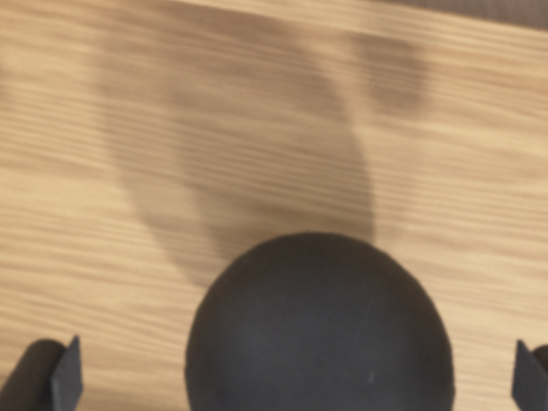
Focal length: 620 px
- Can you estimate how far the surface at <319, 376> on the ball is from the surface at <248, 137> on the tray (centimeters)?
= 7.2
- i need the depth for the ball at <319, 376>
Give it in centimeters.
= 13
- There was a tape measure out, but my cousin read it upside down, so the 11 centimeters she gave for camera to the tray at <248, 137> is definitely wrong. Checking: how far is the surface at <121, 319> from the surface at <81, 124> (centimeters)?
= 6.4
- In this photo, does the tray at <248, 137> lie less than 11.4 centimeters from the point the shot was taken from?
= no
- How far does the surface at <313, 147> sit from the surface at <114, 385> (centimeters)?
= 10.2
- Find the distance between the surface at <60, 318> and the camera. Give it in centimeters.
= 19.7
